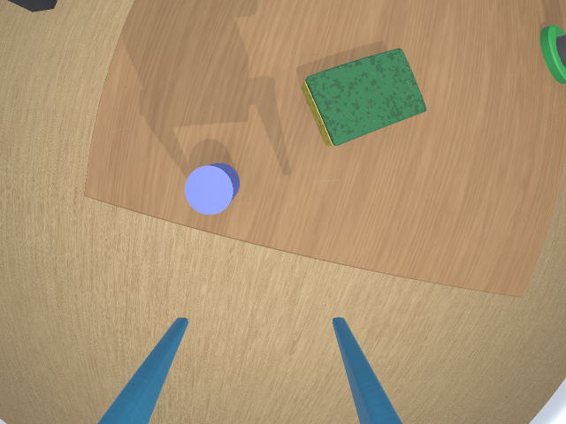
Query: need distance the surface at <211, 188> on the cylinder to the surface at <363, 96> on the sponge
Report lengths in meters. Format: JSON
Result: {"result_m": 0.133}
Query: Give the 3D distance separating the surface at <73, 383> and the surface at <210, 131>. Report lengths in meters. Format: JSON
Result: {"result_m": 2.246}
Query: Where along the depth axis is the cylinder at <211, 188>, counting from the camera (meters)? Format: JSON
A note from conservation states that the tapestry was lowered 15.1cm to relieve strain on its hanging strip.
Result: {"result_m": 0.192}
